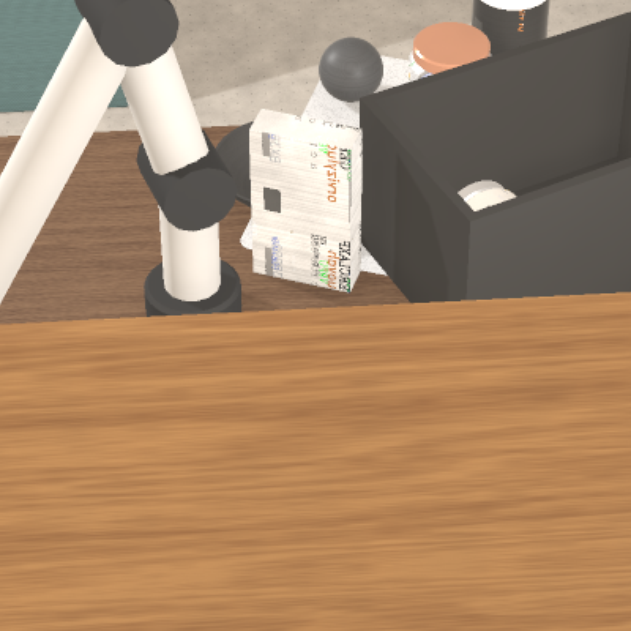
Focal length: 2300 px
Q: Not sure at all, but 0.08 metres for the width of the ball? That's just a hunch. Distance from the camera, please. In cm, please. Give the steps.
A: Actual span: about 6.4 cm
Edges: (319, 70), (382, 70)
Apparent span = 382 - 319 = 63 px
Distance from the camera = focal length * actual span / apparent span = 2300 * 6.4 / 63 = 233.7 cm
